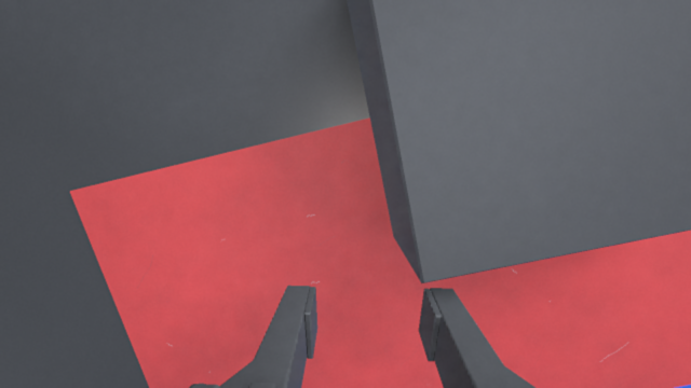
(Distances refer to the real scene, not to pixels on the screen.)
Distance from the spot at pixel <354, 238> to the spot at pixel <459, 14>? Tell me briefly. ~10.5 cm
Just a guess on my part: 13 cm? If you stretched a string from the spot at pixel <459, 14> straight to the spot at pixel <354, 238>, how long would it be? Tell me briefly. I get 10.5 cm.
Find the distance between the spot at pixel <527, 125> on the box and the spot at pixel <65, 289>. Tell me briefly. It's about 24.5 cm.
